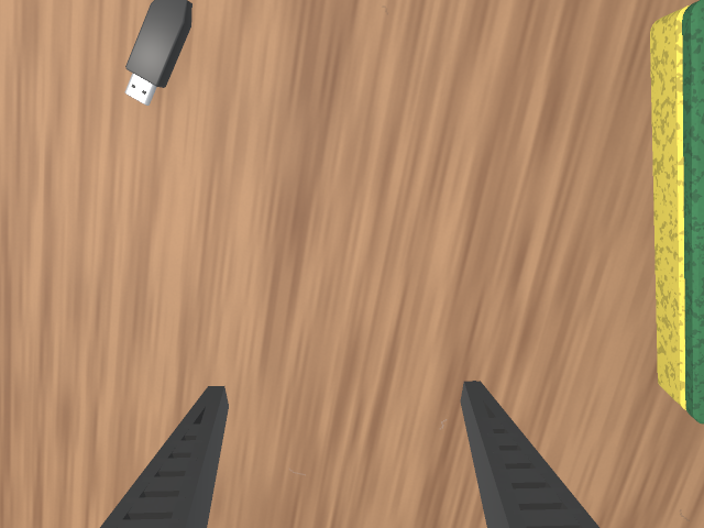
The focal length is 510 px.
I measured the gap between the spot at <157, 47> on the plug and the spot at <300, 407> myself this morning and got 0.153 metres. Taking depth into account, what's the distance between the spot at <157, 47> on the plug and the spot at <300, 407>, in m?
0.153 metres.

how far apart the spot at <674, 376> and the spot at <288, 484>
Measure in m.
0.165 metres.

